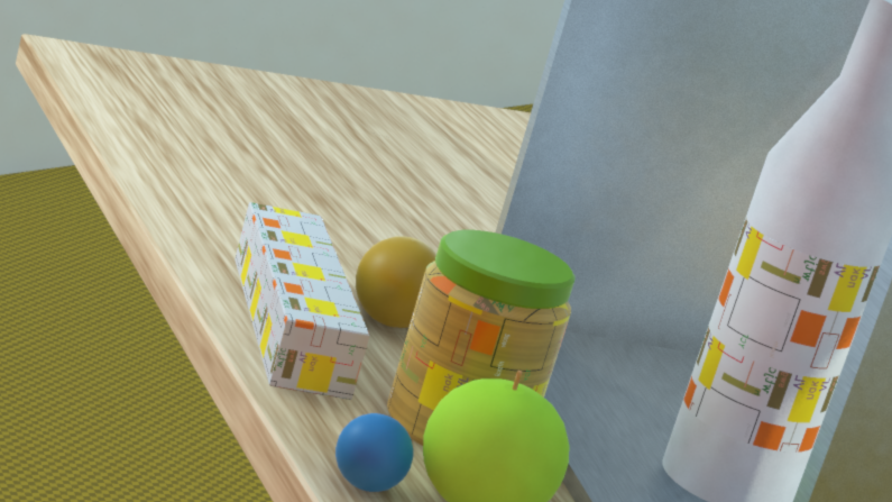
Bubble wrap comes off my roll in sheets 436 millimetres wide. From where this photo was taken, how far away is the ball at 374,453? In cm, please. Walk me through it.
Physical size ≈ 3.9 cm
Edge pixels: (346, 425), (401, 480)
Apparent size = √((401 − 346)² + (480 − 425)²) = 78 px
Focal length ≈ 1940 px
Distance = focal length × physical size / apparent size = 1940 × 3.9 / 78 = 97.0 cm
